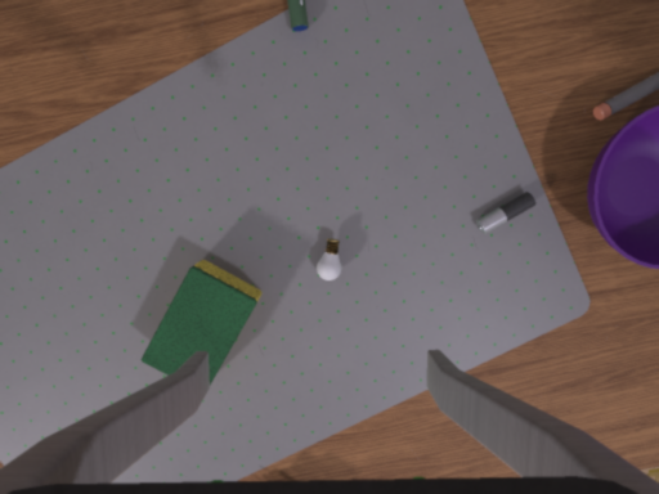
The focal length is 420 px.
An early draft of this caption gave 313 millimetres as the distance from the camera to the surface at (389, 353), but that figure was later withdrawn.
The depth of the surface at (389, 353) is 400 millimetres.
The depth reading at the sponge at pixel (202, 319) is 356 millimetres.
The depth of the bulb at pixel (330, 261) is 365 millimetres.
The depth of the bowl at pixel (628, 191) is 375 millimetres.
